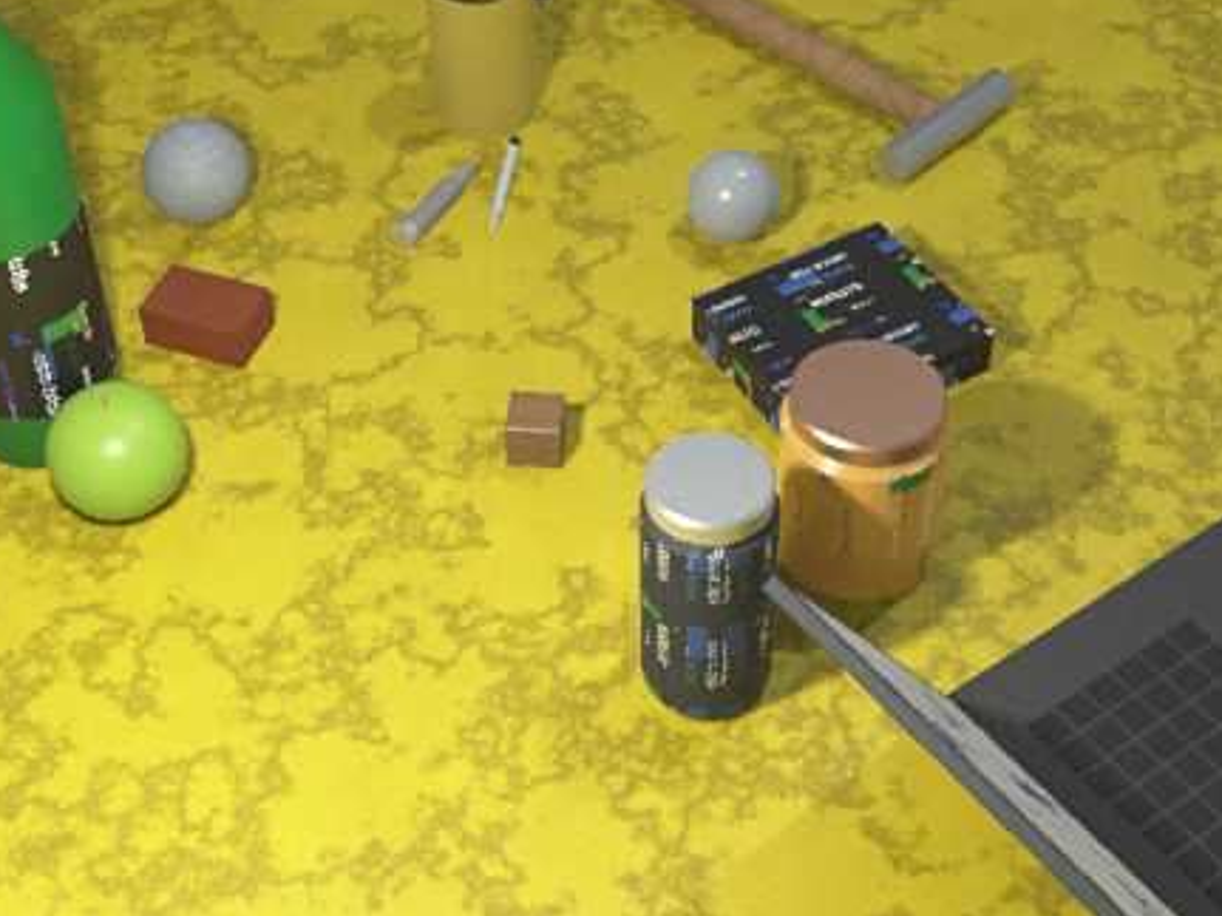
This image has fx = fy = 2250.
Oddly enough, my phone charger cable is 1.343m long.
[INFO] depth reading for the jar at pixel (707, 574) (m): 1.035
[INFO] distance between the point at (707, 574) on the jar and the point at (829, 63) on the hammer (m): 0.53
